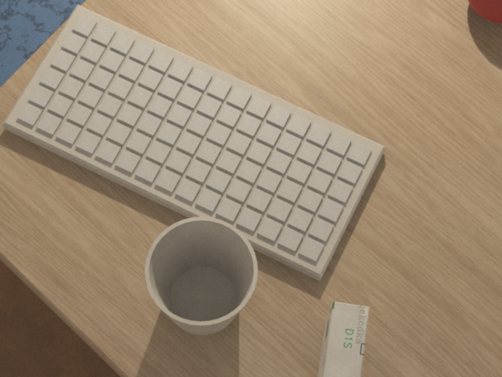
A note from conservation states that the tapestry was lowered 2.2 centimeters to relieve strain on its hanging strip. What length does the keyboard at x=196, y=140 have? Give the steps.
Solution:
Depth ≈ 99.8 cm
Opposite edges: (40, 63), (353, 214)
Size in the image = √((353 - 40)² + (214 - 63)²) = 348 px
Focal length ≈ 1170 px
Actual size = depth × size in the image / focal length = 99.8 × 348 / 1170 = 29.7 cm
